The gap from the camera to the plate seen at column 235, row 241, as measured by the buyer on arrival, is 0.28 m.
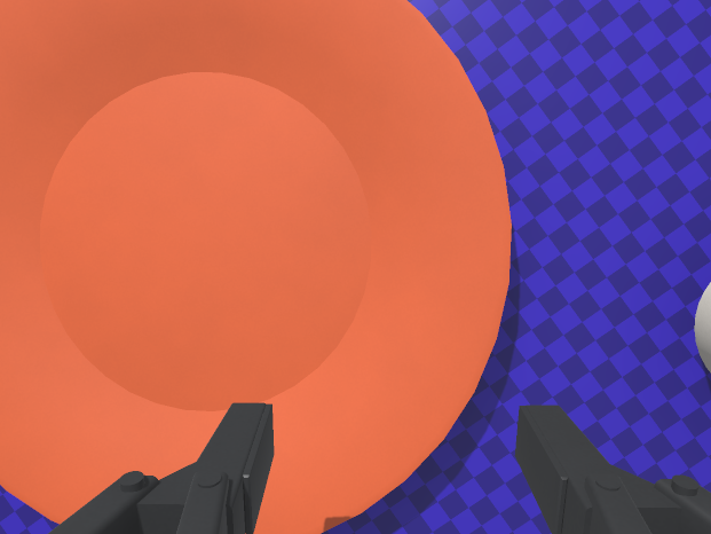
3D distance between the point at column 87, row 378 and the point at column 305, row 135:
0.171 m
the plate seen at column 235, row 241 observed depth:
0.28 m
